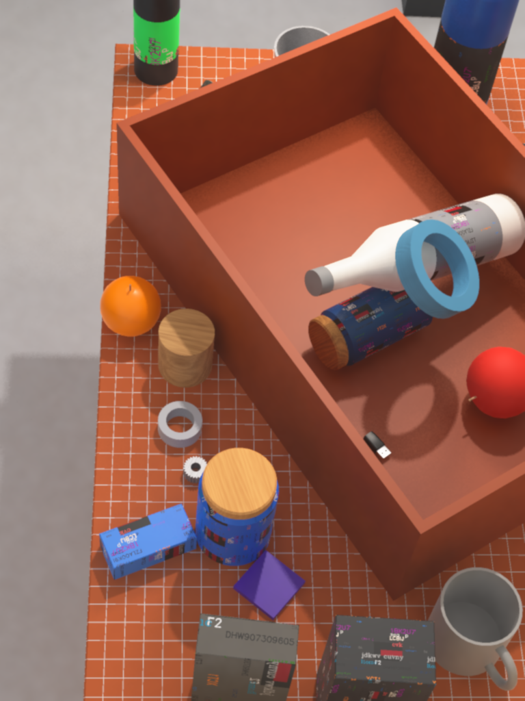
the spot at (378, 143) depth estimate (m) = 1.8
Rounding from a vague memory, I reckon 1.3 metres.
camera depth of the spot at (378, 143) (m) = 1.8
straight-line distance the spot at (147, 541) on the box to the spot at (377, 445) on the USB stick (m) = 0.3
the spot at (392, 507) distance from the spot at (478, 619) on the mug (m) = 0.2
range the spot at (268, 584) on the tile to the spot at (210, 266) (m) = 0.4
